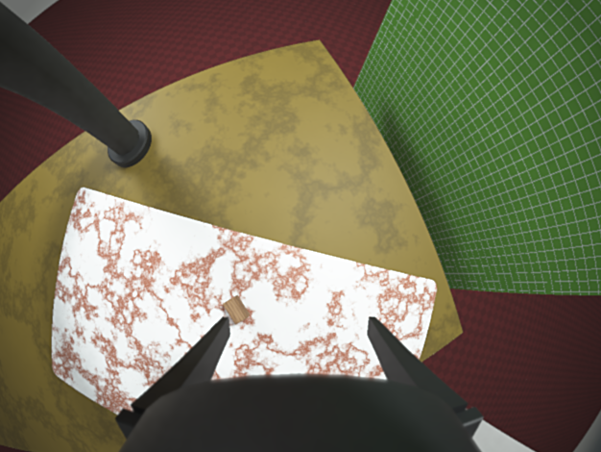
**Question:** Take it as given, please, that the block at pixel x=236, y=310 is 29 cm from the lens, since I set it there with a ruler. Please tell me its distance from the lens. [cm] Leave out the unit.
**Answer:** 29

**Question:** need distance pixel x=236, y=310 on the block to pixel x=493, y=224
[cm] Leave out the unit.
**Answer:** 44.6

